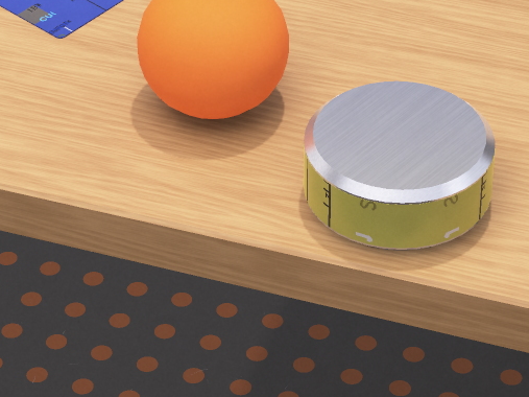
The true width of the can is 0.083 meters.
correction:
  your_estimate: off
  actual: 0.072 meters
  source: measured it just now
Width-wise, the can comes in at 0.072 meters.
